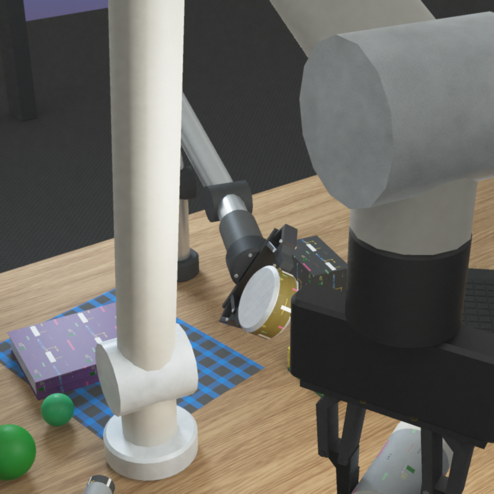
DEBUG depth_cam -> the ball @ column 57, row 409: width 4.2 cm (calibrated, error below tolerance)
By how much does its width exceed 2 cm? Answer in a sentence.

It works out to 2.2 cm.

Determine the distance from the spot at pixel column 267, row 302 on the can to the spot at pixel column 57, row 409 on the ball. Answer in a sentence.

The distance from the spot at pixel column 267, row 302 on the can to the spot at pixel column 57, row 409 on the ball is 32.7 cm.

